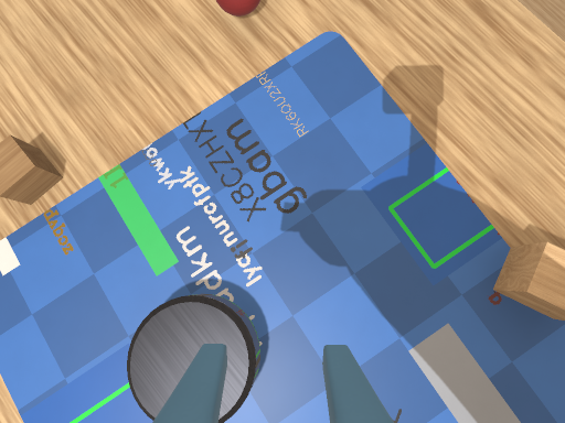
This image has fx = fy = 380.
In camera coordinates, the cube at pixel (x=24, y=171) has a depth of 27.8 centimetres.
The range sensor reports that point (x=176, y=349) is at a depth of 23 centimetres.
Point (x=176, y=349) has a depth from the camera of 23 centimetres.
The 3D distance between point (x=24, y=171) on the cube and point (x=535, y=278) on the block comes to 32.6 centimetres.
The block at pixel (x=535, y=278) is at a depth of 21.7 centimetres.
